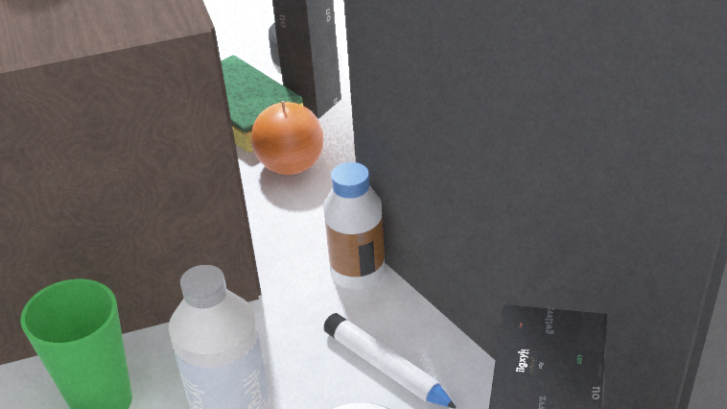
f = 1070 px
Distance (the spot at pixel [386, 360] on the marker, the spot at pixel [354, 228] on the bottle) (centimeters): 11.4
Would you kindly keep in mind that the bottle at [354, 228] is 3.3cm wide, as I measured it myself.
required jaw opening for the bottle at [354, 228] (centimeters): 3.3
